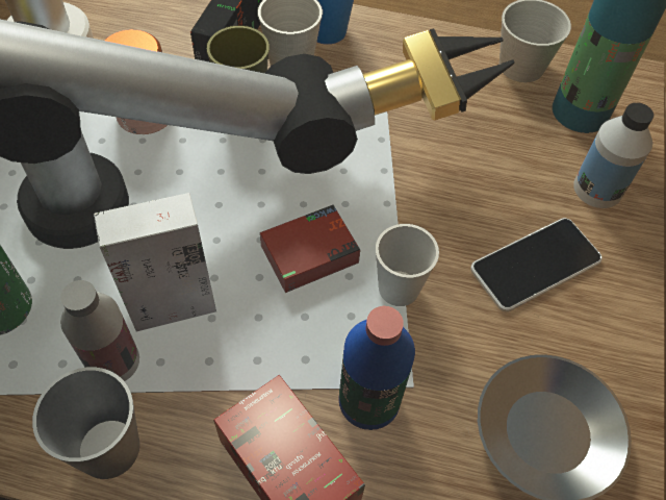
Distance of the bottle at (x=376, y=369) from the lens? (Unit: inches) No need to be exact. 25 in
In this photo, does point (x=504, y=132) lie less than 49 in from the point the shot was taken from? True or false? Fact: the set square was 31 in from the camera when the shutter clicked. true
